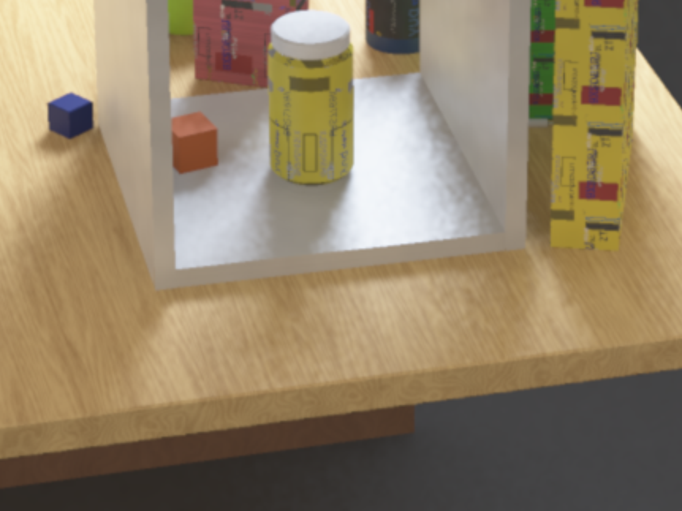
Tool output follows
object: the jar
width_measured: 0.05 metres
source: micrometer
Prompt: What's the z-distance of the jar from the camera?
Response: 2.09 metres

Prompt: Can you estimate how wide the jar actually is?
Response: 0.05 metres

